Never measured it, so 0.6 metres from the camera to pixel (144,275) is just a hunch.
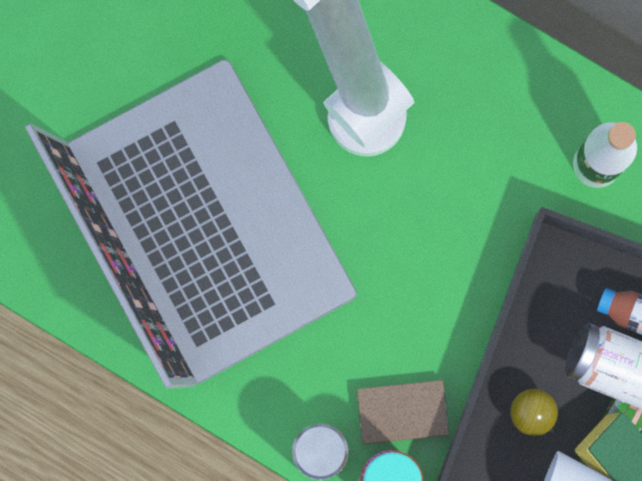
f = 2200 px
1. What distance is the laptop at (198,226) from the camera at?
2.74 metres
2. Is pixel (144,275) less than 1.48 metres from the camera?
no
